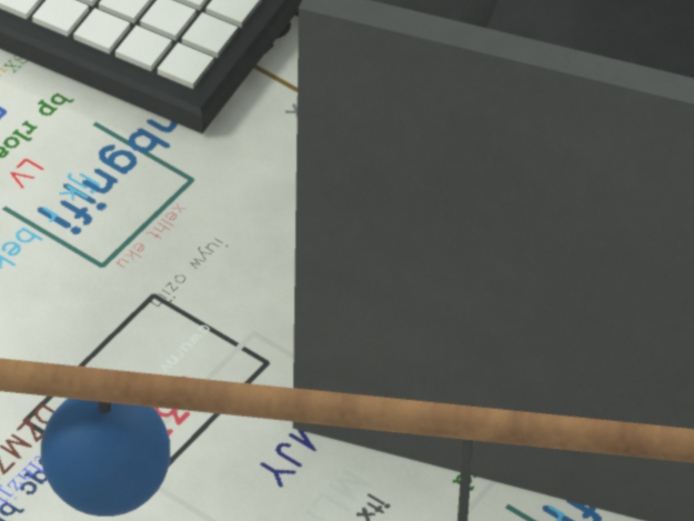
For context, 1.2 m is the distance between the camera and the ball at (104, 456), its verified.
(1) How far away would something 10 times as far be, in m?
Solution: That would be 12 m.
